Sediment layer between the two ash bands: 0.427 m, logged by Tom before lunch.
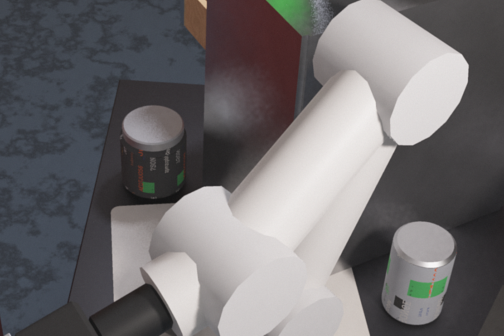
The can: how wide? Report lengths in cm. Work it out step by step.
Distance from the camera ~ 119.4 cm
Edge pixels: (388, 265), (448, 280)
Span in pixels = sqrt((448 - 388)**2 + (280 - 265)**2) = 62 px
Focal length ~ 1020 px
Real span = distance from the camera * span in pixels / focal length = 119.4 * 62 / 1020 = 7.3 cm
